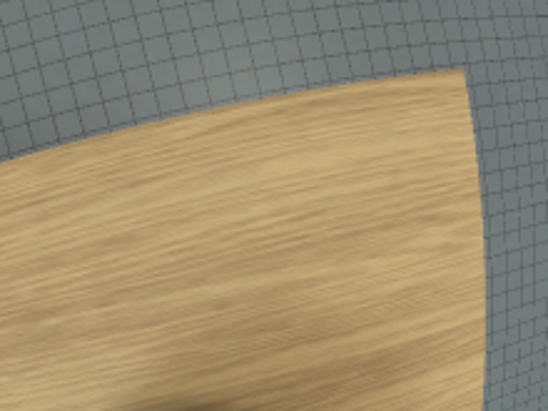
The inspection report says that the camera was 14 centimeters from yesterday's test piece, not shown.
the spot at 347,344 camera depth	23 centimeters
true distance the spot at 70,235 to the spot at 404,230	14 centimeters
